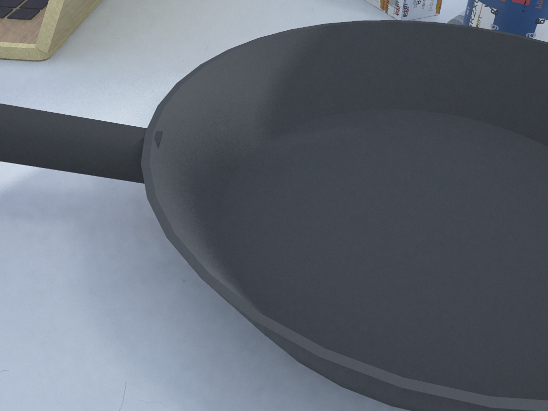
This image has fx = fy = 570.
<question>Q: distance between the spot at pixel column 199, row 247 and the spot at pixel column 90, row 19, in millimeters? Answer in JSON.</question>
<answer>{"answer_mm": 294}</answer>
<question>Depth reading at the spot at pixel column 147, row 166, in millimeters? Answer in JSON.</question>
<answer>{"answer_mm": 205}</answer>
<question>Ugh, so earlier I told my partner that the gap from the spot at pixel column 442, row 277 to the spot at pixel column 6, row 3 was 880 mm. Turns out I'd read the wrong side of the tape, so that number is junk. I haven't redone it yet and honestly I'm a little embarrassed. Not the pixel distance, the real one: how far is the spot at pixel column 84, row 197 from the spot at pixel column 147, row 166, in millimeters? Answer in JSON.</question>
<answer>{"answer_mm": 71}</answer>
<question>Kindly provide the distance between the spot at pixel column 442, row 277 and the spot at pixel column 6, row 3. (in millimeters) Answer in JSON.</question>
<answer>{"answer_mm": 359}</answer>
